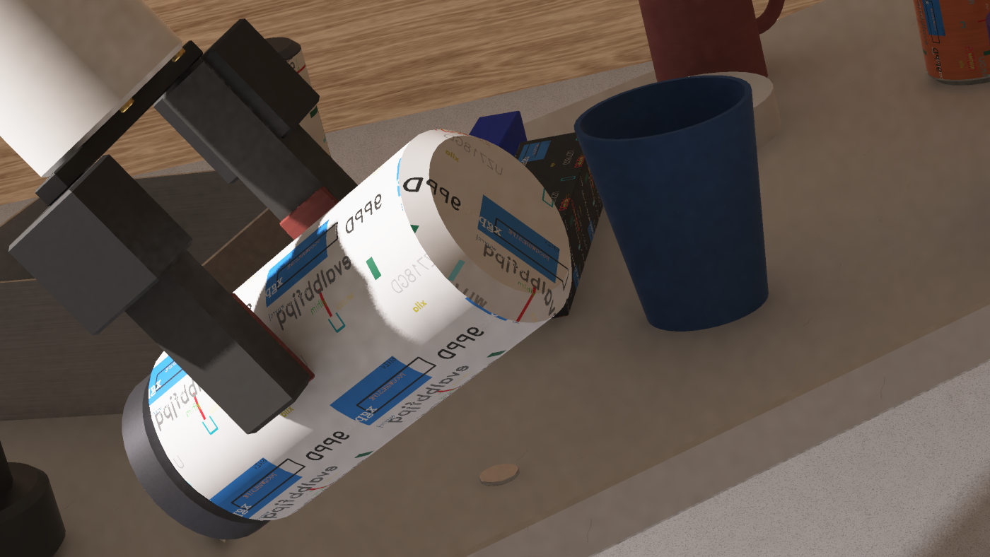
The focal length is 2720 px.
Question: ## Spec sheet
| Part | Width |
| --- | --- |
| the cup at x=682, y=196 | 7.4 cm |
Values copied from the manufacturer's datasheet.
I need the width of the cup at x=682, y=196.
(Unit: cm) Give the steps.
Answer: Real span = 7.4 cm (your figure)
Answer: 7.4 cm
